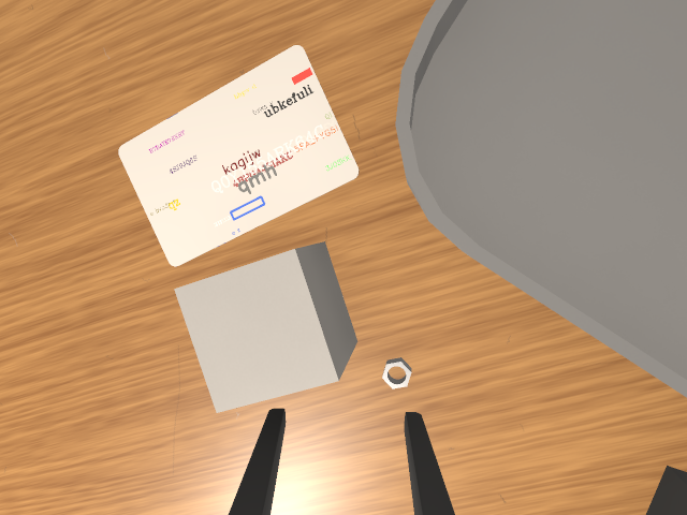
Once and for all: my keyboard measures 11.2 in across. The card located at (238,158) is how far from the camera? approximately 6.4 in
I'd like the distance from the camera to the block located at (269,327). approximately 4.9 in
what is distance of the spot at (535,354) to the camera approximately 6 in
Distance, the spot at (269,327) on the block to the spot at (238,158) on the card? approximately 2.9 in
